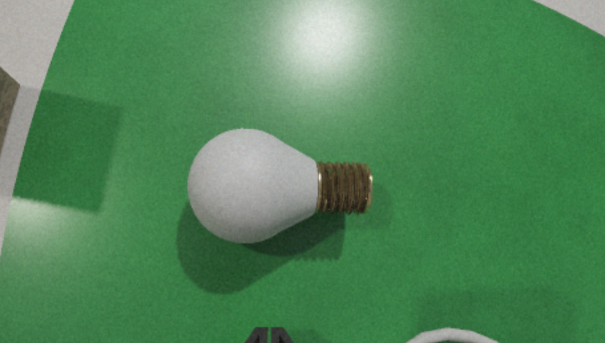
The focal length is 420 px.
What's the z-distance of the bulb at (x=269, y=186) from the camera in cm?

11.2

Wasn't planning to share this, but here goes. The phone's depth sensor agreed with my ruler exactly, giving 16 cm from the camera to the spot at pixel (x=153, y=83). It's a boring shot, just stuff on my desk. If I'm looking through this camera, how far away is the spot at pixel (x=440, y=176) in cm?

17

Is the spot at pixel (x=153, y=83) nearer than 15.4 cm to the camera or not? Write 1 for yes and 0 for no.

0

